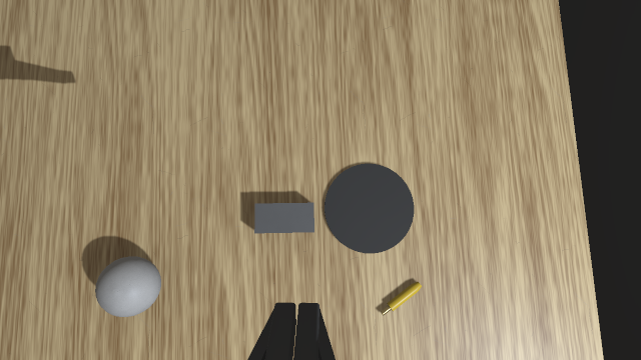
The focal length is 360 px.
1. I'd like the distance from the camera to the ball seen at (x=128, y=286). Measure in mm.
About 330 millimetres.
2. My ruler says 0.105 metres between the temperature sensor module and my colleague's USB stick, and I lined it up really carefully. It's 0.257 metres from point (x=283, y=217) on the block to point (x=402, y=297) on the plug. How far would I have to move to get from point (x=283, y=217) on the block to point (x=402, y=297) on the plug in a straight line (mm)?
The stated value is 257 millimetres.
